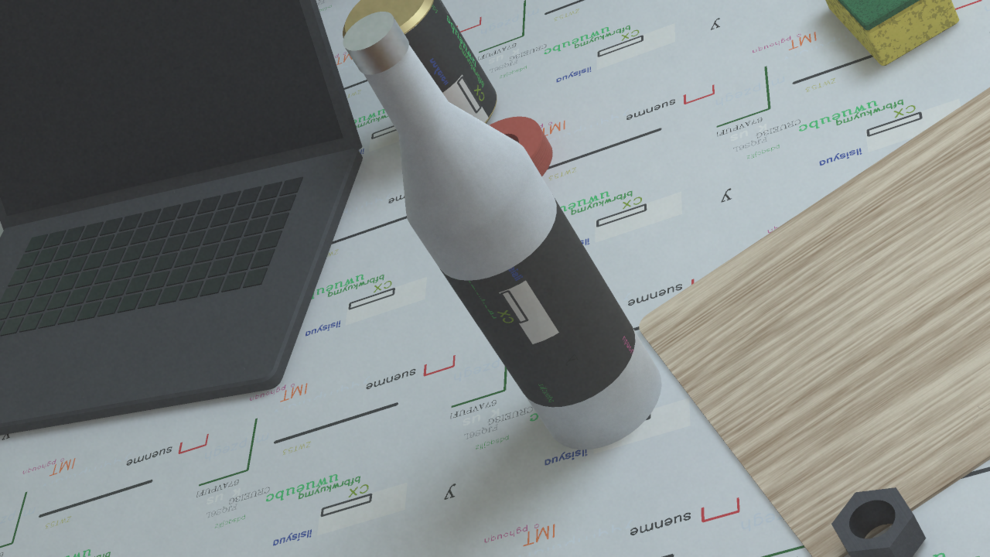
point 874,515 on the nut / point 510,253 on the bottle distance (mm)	239
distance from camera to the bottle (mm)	1133
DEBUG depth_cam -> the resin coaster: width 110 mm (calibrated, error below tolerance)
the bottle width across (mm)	74
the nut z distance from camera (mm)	1086
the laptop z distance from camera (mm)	1631
